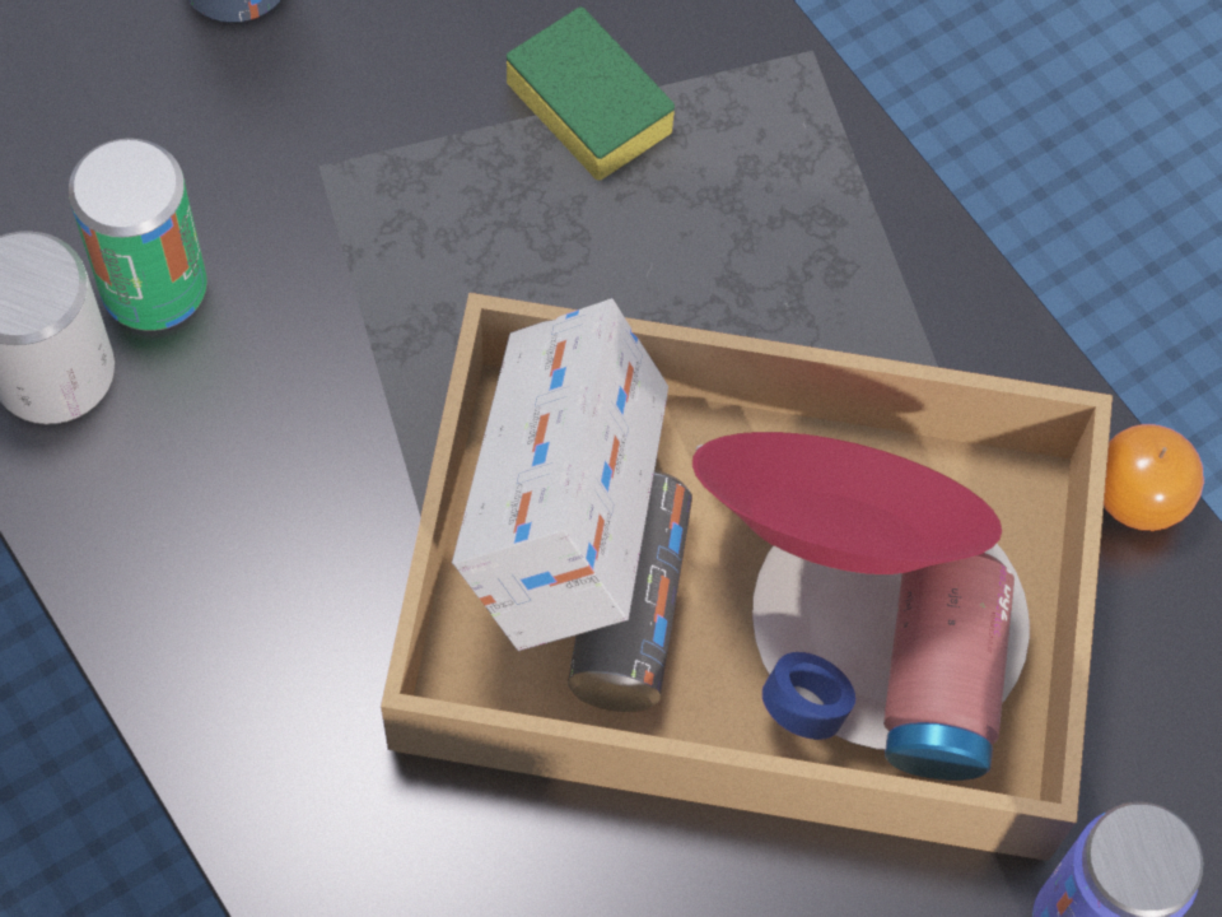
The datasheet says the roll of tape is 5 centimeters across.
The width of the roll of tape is 5 centimeters.
